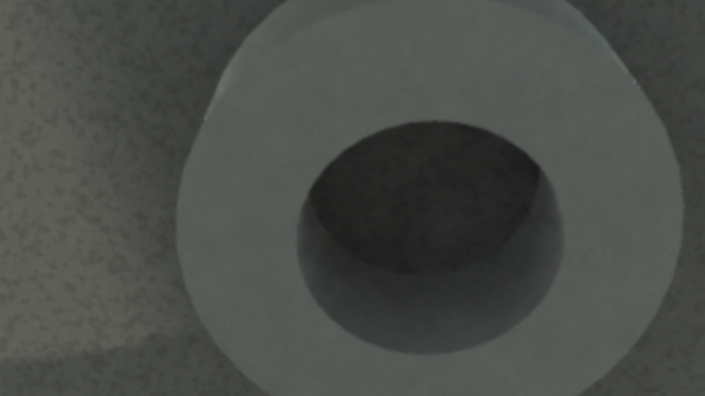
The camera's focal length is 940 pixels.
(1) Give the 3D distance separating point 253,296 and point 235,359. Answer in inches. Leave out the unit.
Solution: 0.4
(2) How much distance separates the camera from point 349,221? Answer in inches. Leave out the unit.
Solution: 5.2
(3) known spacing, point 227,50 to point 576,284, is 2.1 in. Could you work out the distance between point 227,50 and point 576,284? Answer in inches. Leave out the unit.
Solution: 2.1
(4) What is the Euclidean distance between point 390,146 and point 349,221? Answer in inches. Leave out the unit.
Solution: 0.5
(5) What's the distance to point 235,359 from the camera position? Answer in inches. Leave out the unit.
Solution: 4.7
